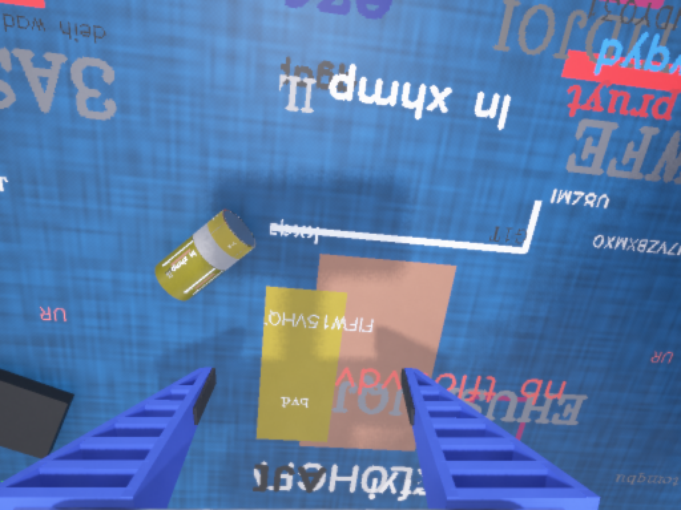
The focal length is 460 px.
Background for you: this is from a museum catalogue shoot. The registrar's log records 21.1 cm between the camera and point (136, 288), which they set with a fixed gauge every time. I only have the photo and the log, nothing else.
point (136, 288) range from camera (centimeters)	21.1
